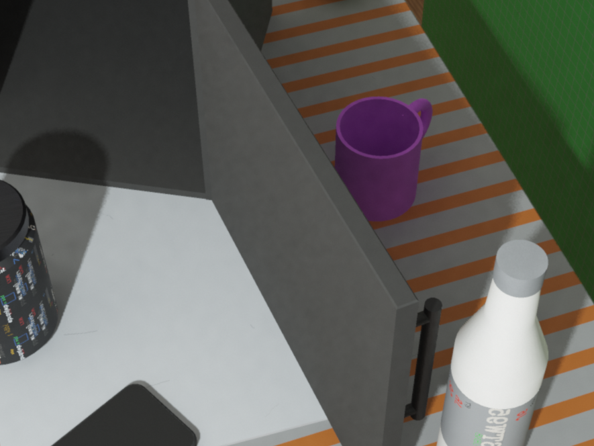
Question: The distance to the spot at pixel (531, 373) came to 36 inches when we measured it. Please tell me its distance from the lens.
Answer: 36 inches

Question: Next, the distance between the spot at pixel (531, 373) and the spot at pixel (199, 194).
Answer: Approximately 18.6 inches

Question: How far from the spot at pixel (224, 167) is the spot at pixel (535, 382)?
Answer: Approximately 15.3 inches

